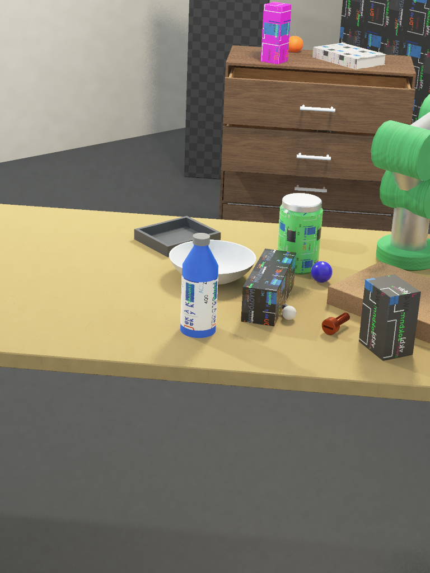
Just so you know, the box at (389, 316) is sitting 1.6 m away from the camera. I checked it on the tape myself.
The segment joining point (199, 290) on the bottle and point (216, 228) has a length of 0.5 m.
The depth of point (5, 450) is 2.6 m.
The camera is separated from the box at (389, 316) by 1.6 m.
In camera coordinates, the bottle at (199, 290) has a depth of 1.6 m.
